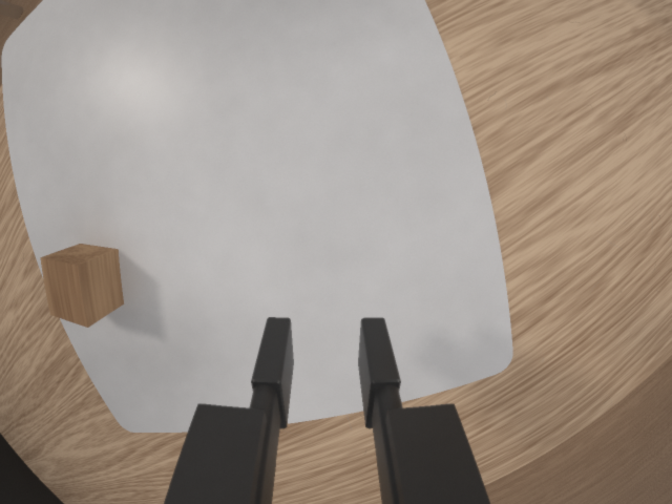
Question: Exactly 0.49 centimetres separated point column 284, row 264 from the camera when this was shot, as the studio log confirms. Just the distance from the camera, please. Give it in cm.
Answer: It looks closer to 17.4 centimetres, so I'd double-check that 0.49 centimetres.

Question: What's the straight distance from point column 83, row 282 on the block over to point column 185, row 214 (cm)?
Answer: 7.3 centimetres.

